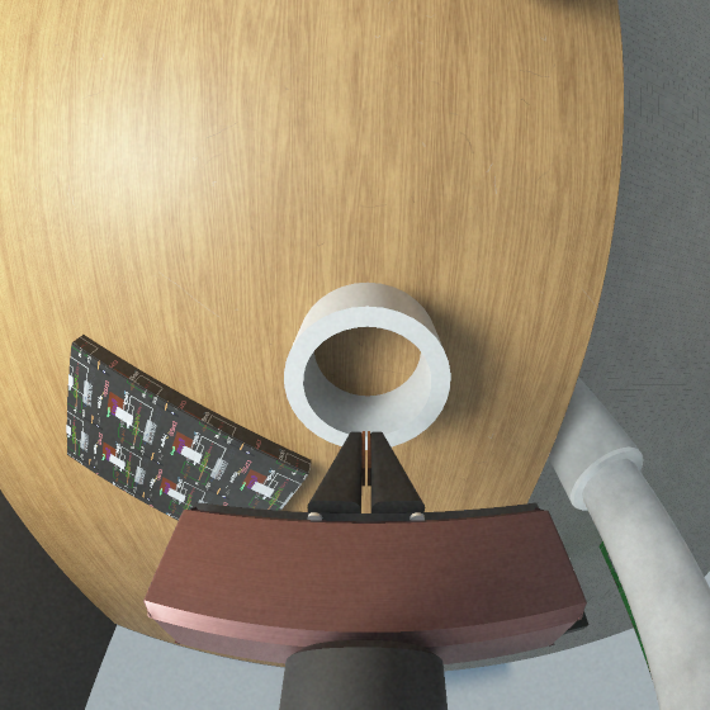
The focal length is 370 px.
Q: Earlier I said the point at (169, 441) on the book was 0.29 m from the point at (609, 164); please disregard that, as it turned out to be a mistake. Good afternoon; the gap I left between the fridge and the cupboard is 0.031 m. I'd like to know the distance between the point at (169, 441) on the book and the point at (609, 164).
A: ~0.408 m.
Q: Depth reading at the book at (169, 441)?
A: ~0.284 m.
